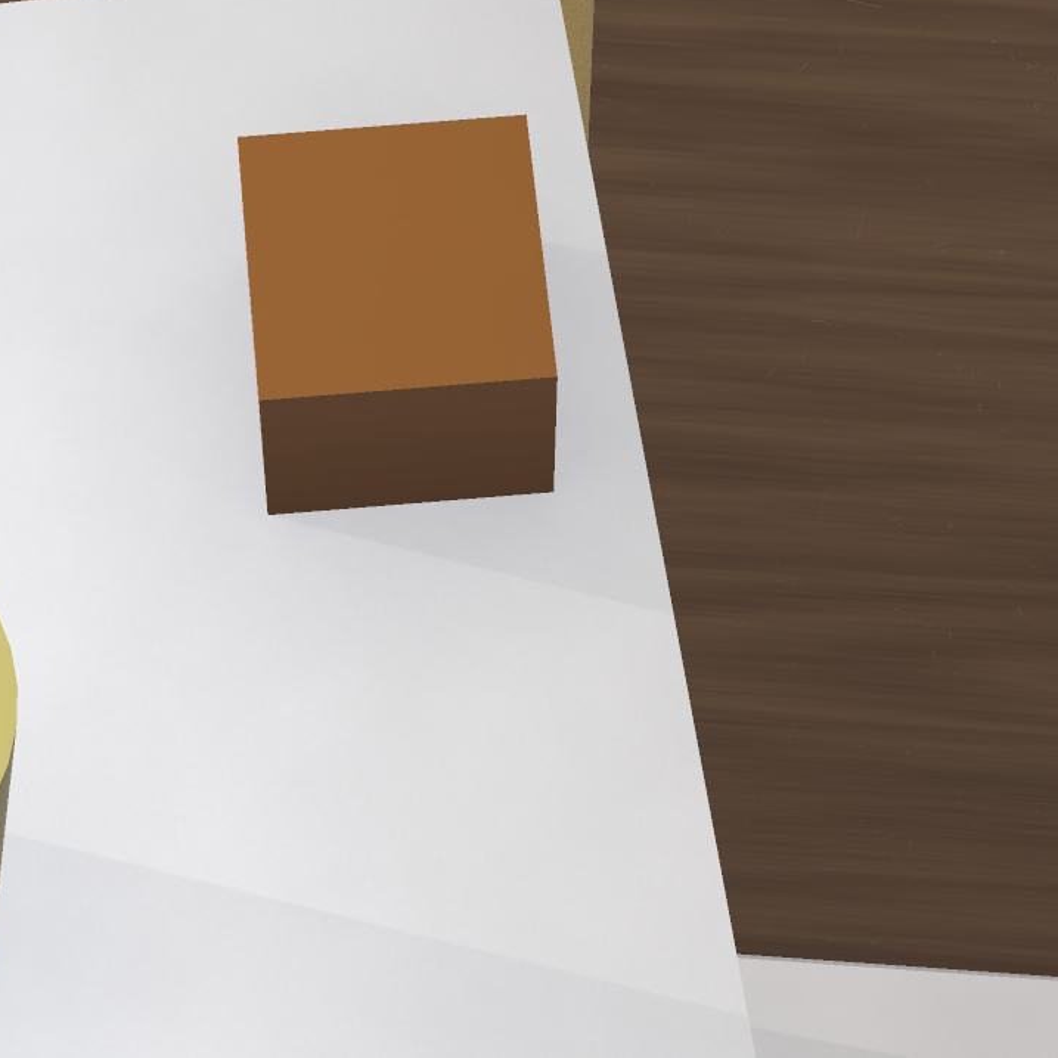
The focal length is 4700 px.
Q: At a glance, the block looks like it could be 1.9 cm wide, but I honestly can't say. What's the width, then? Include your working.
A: Distance ≈ 76.7 cm
Opposite edges: (253, 326), (547, 302)
Apparent span = √((547 − 253)² + (326 − 302)²) = 295 px
Physical span = distance × apparent span / focal length = 76.7 × 295 / 4700 = 4.8 cm
